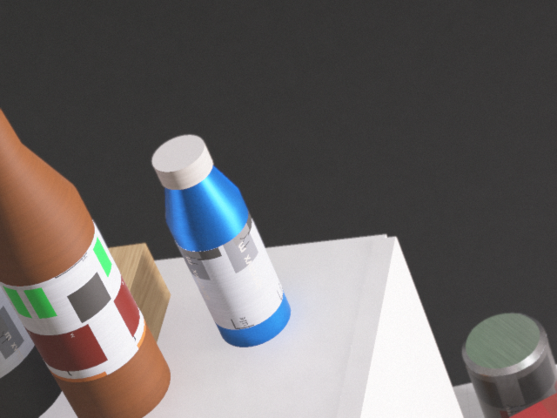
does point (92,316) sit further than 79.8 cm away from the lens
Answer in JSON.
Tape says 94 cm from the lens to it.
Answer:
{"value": true}
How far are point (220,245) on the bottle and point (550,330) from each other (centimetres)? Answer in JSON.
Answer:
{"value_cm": 169.5}
